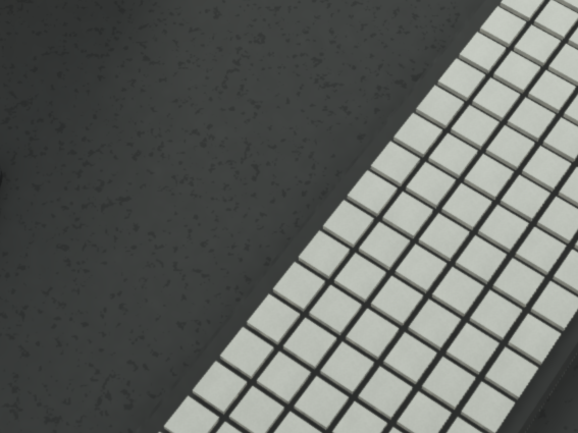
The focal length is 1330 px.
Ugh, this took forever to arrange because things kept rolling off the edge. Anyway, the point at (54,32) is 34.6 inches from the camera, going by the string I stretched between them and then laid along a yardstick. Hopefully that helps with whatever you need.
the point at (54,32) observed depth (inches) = 34.6
